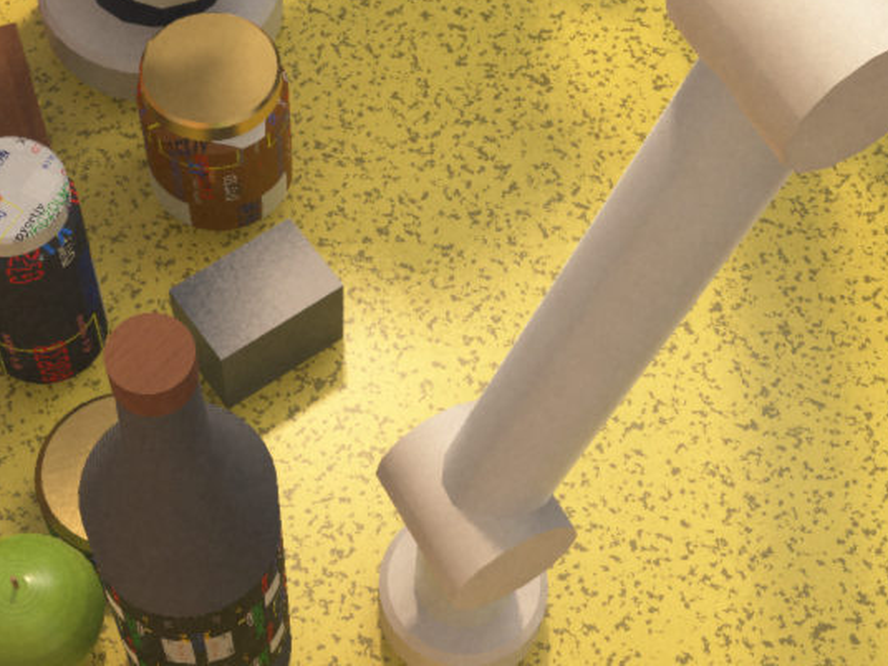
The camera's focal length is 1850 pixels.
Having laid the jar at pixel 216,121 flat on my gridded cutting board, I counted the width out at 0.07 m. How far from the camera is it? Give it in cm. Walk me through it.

Physical span ~ 7.0 cm (given)
Endpoints: (141, 129), (289, 114)
Span in the image = sqrt((289 - 141)**2 + (129 - 114)**2) = 149 px
Distance = focal length * physical span / span in the image = 1850 * 7.0 / 149 = 86.9 cm
